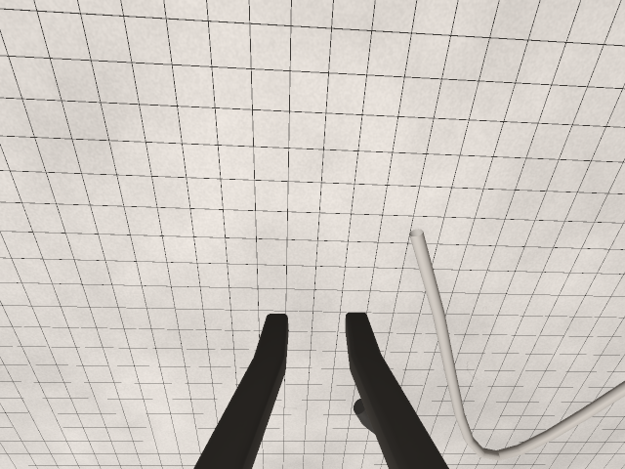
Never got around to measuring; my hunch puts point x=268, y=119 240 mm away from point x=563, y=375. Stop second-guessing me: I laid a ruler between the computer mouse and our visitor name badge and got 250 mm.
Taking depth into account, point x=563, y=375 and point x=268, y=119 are 154 mm apart.
